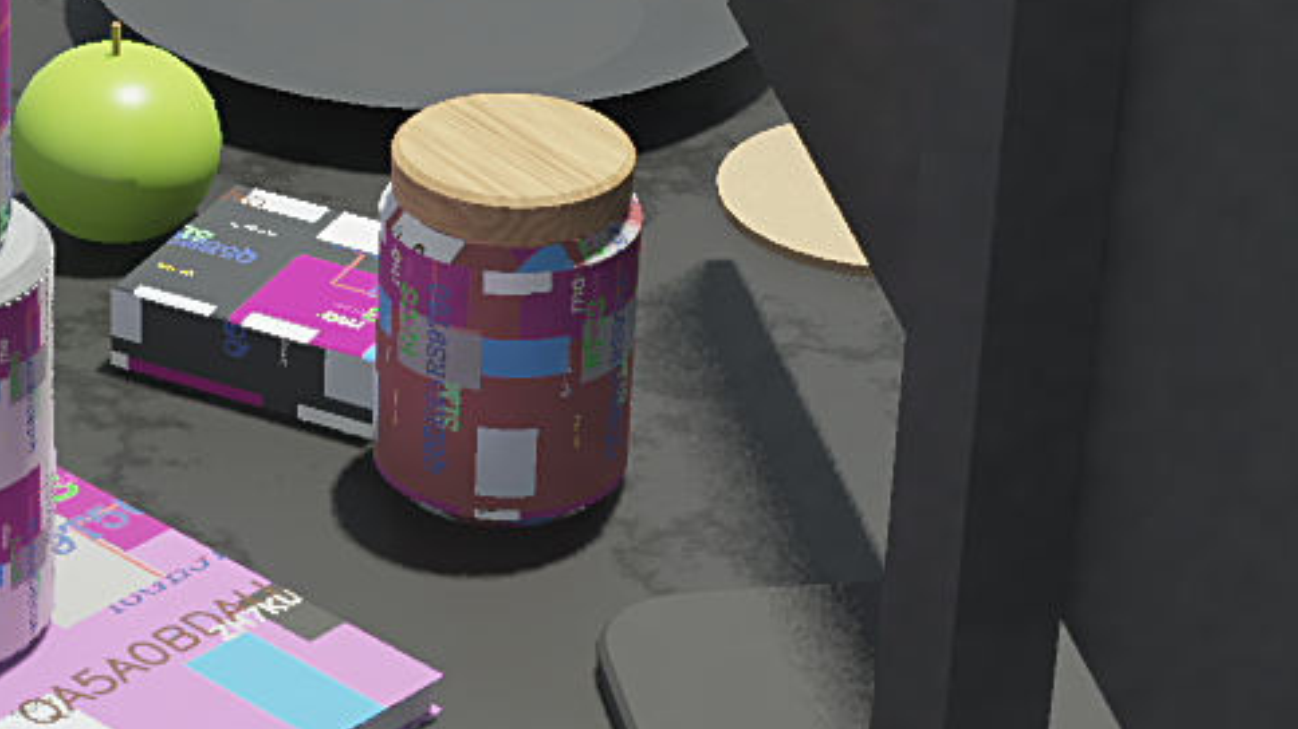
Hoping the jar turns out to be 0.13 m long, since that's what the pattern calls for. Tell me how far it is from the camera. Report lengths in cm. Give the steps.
Real size ≈ 11.5 cm
Endpoints: (501, 526), (514, 95)
Size in pixels = √((514 − 501)² + (526 − 95)²) = 431 px
Focal length ≈ 4710 px
Depth = focal length × real size ÷ size in pixels = 4710 × 11.5 ÷ 431 = 125.7 cm
